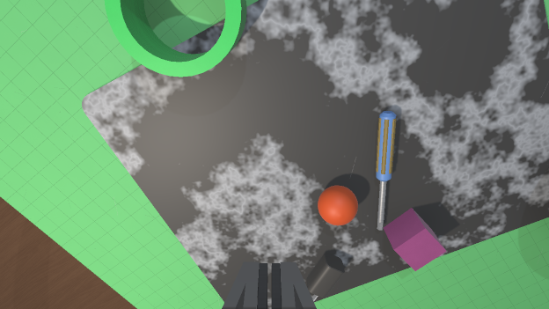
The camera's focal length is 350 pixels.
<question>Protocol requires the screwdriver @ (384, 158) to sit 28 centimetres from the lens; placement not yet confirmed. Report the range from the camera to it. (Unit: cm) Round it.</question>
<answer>Around 33 centimetres.</answer>
